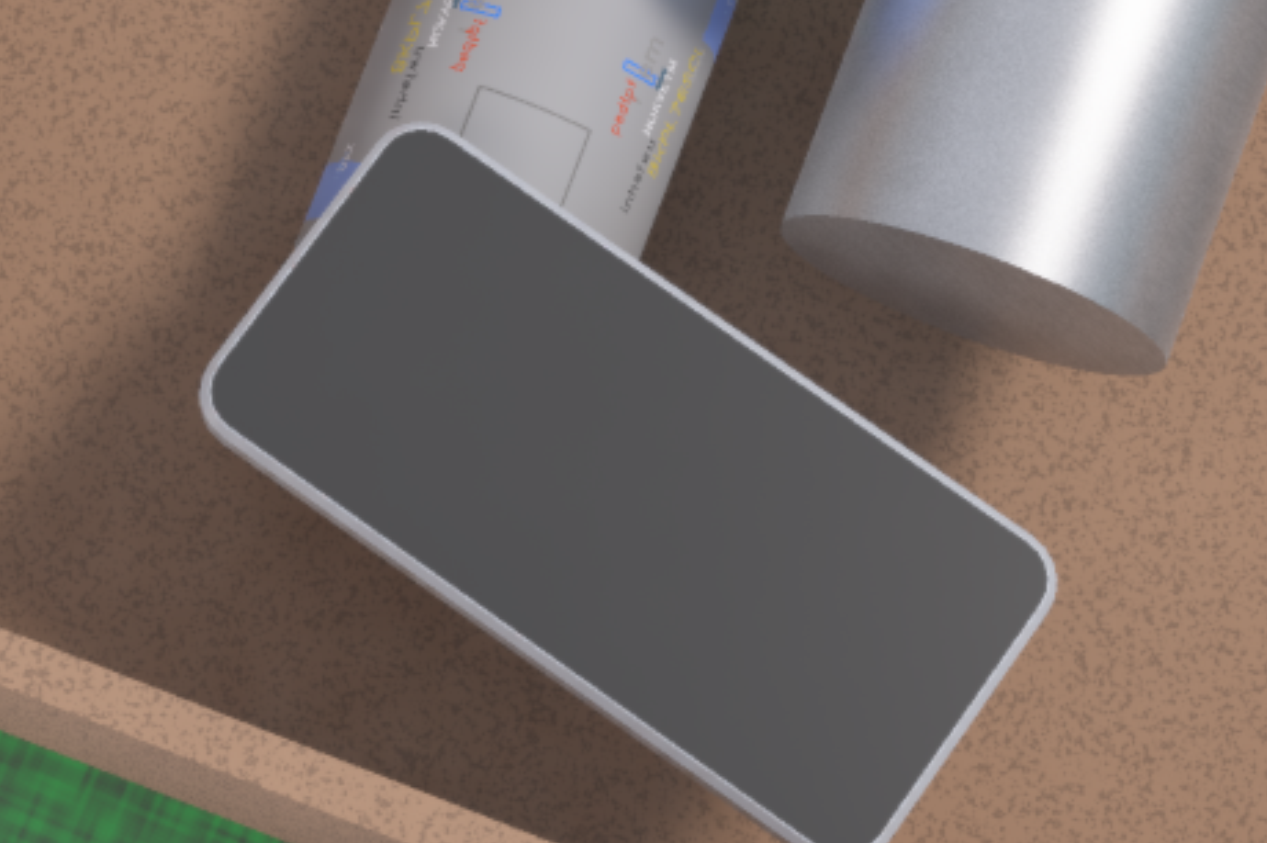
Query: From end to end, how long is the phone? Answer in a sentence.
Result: It comes to about 0.151 metres.
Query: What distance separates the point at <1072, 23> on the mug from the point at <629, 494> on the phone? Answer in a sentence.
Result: It comes to 0.119 metres.
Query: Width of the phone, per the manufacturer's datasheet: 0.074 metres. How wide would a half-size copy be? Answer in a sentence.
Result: That comes to 0.037 metres.
